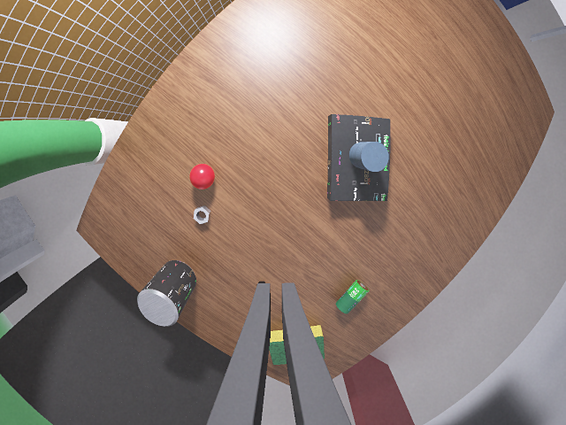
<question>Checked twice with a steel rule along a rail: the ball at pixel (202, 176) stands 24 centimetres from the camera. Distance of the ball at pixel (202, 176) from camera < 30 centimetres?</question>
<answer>yes</answer>
